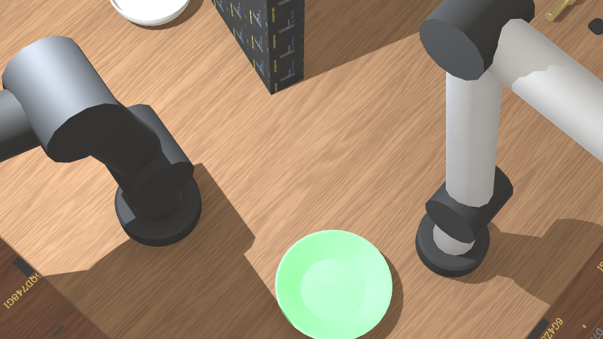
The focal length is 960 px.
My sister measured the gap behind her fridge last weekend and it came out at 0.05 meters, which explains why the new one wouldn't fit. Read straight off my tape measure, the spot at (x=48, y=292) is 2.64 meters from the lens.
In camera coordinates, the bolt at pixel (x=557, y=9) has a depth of 1.9 meters.
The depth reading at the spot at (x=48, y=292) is 2.64 meters.
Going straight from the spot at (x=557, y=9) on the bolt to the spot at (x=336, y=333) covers 0.79 meters.
